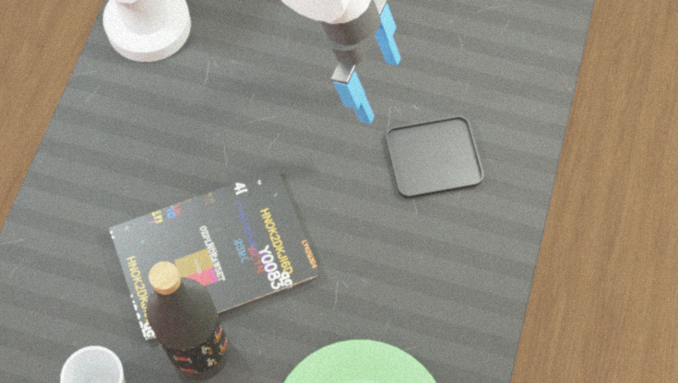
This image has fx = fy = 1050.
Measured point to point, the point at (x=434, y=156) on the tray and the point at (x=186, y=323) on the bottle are 473 millimeters apart.
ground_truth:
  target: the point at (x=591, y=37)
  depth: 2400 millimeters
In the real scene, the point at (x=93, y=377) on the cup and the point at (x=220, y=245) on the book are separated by 235 millimeters, point to point.
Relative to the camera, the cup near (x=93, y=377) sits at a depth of 1348 millimeters.
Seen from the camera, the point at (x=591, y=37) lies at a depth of 2400 millimeters.
